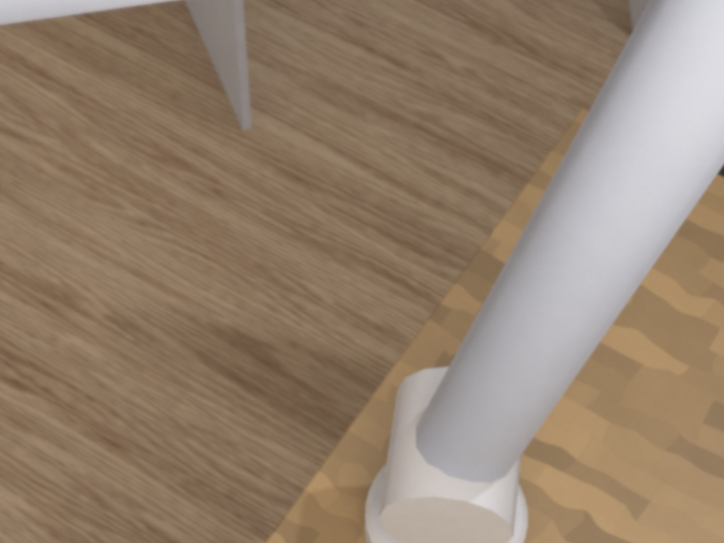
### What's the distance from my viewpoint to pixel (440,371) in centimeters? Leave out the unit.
112

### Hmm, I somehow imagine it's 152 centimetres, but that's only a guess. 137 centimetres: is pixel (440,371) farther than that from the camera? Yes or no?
No

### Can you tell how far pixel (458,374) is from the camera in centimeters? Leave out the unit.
100

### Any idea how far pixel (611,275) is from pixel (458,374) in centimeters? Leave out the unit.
18

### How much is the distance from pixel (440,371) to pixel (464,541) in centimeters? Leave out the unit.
12

